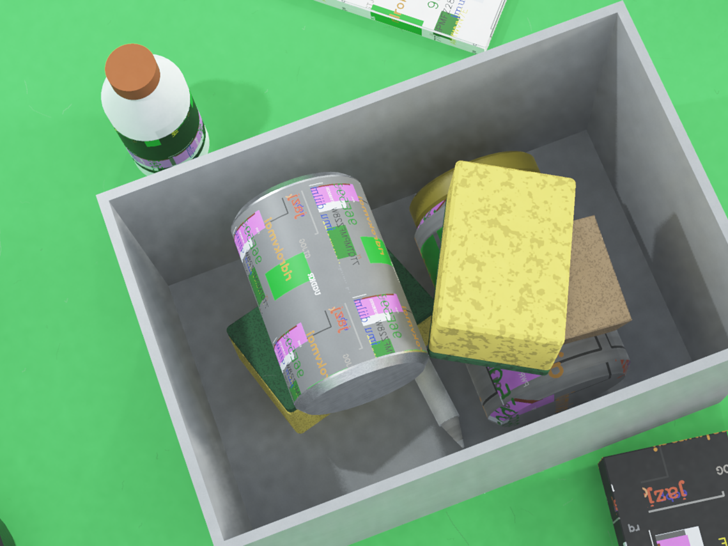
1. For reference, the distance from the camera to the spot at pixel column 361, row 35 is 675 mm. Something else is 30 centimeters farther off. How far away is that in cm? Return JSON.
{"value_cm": 97.5}
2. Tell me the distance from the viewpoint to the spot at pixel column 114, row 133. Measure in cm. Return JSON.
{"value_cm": 66.8}
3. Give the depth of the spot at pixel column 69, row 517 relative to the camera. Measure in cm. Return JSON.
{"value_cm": 61.7}
